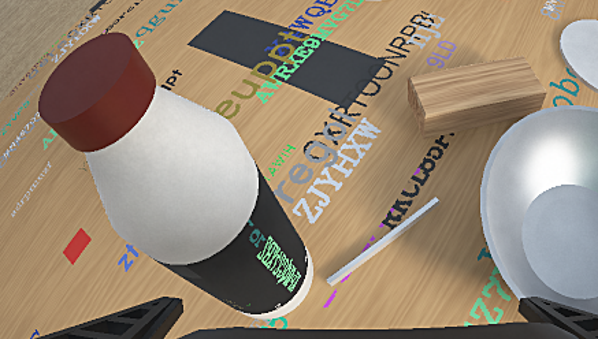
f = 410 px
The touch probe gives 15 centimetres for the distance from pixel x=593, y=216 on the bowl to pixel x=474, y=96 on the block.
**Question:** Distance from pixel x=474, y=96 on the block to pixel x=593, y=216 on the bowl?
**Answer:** 15 centimetres

